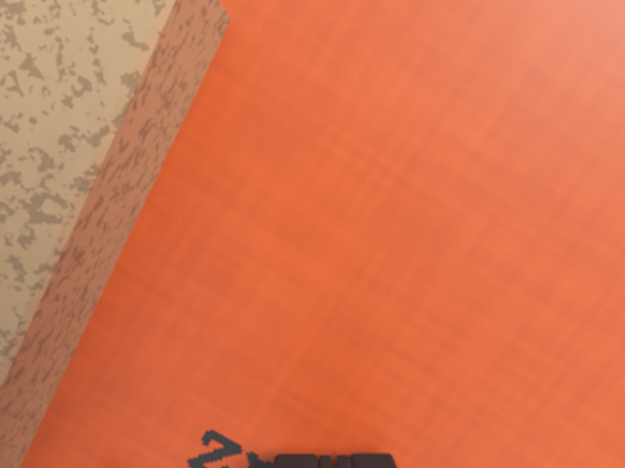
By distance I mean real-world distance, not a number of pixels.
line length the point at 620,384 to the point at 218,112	7.2 cm.
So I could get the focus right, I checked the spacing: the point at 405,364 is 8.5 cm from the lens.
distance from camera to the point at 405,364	8.5 cm.
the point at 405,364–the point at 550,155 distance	3.7 cm.
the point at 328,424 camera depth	8.7 cm.
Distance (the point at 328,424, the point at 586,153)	5.5 cm.
